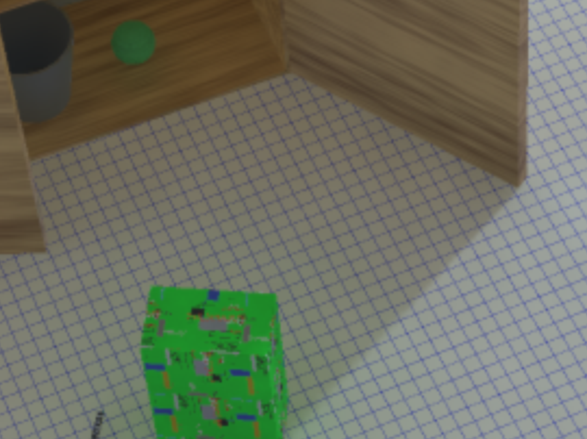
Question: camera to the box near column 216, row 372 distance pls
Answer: About 2.2 meters.

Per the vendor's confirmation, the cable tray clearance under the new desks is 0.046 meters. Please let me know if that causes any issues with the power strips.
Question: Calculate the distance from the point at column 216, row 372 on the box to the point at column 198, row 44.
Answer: About 0.4 meters.

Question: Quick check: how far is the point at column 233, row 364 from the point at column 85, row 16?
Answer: About 0.5 meters.

